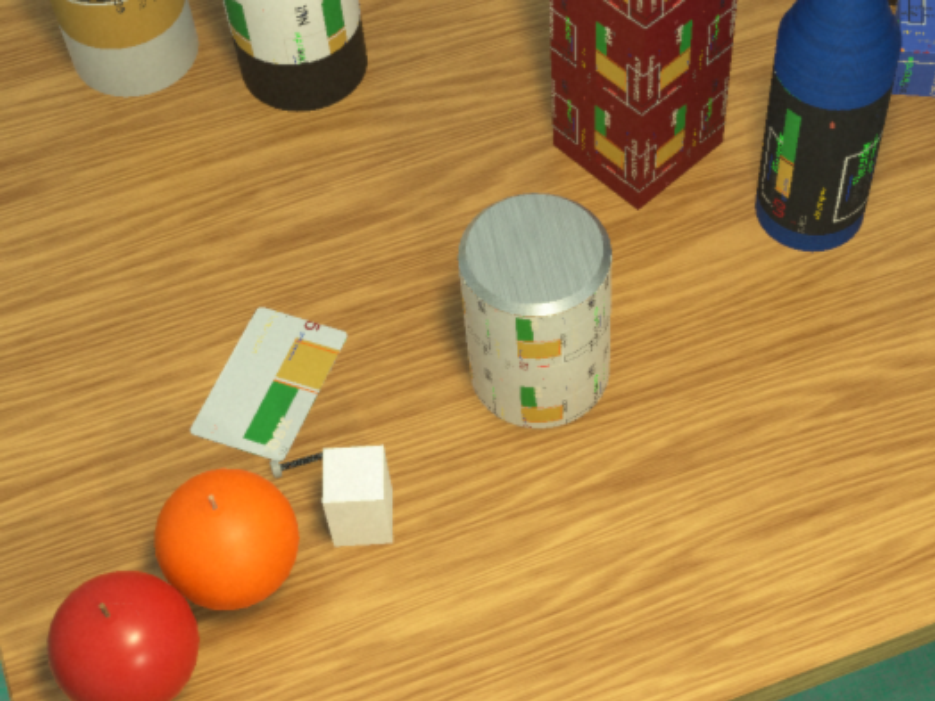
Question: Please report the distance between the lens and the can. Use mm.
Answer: 799 mm.

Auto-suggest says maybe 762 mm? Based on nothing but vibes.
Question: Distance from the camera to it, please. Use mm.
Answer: 799 mm.

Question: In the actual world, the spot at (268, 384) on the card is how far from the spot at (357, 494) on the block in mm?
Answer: 119 mm.

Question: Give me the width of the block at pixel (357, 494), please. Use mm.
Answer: 32 mm.

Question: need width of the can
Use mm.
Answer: 70 mm.

